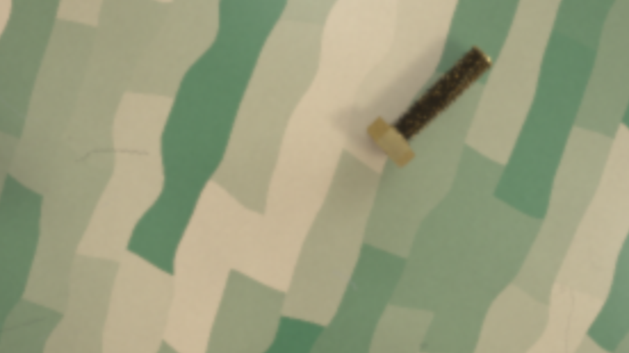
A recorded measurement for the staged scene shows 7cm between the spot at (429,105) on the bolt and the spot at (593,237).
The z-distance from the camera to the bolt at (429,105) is 19cm.
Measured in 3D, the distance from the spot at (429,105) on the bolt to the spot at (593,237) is 7cm.
